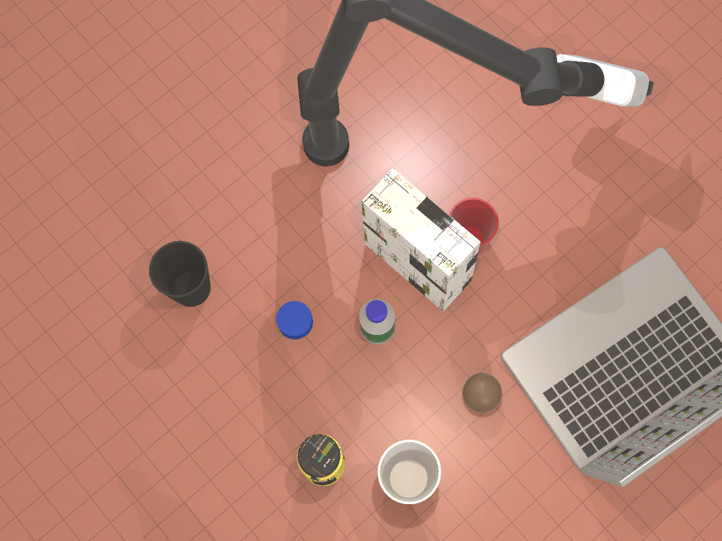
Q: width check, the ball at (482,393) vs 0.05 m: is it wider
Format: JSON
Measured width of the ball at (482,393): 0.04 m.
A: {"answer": false}
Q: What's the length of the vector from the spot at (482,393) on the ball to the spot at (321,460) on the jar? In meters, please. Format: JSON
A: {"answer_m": 0.18}
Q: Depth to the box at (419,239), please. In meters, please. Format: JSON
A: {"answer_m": 1.13}
